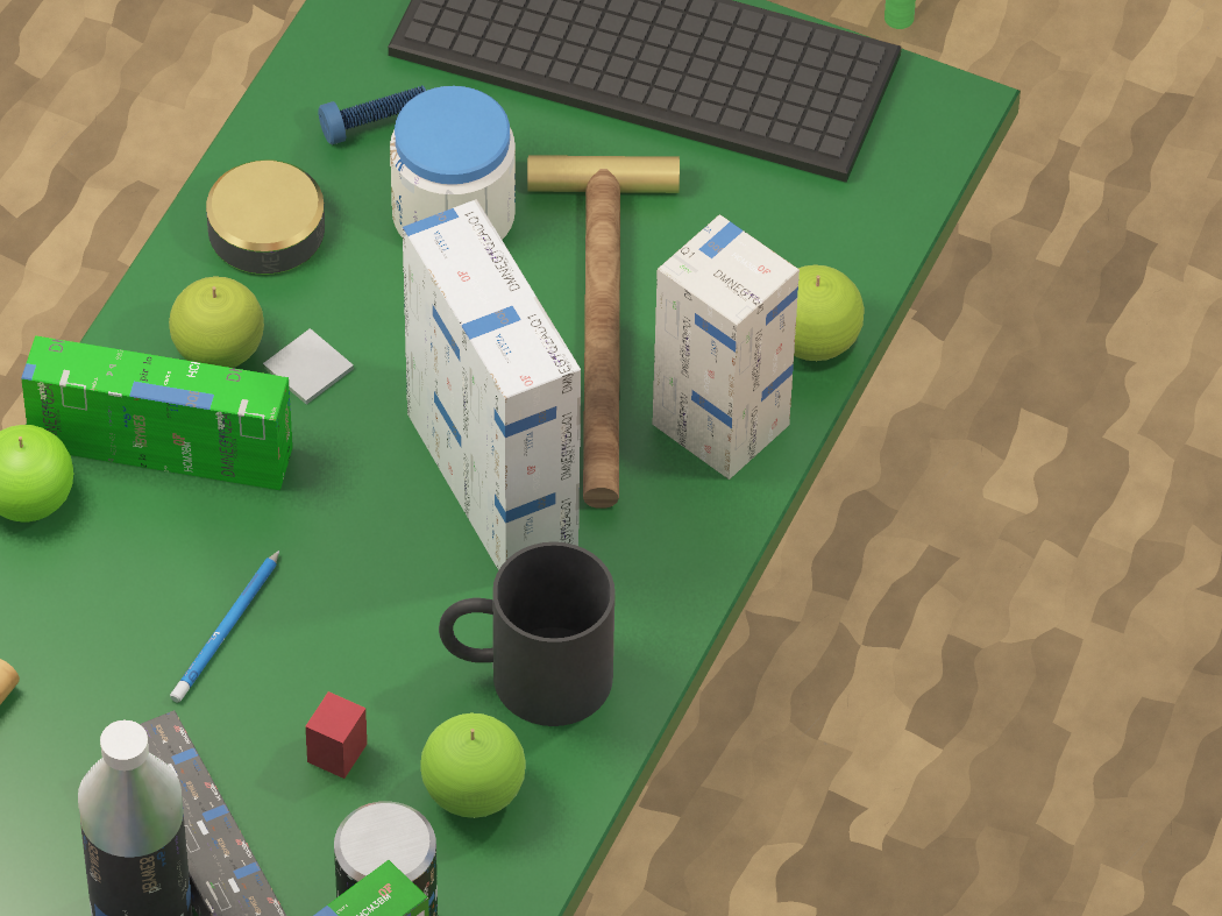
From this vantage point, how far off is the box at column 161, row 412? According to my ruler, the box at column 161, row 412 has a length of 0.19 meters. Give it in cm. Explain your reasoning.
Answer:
Actual span ≈ 19.0 cm, as given
Edges: (22, 390), (291, 435)
Span in pixels = √((291 − 22)² + (435 − 390)²) = 273 px
Focal length ≈ 5580 px
Distance = focal length × actual span ÷ span in pixels = 5580 × 19.0 ÷ 273 = 388.4 cm
